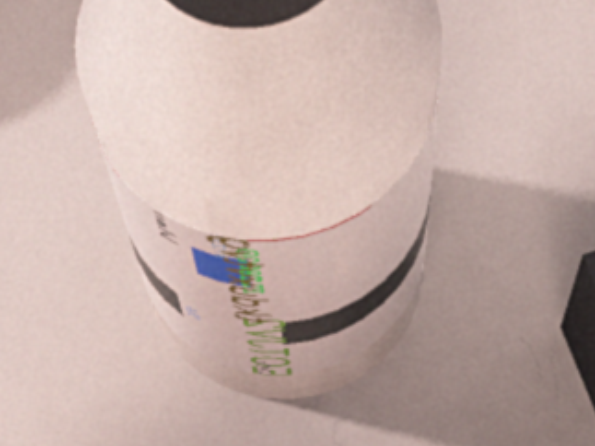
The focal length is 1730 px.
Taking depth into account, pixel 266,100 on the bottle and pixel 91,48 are 3.2 cm apart.
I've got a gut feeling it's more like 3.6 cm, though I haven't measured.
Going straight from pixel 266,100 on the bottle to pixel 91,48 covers 3.2 cm.
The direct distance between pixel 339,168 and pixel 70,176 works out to 12 cm.
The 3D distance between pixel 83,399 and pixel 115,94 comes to 10.4 cm.
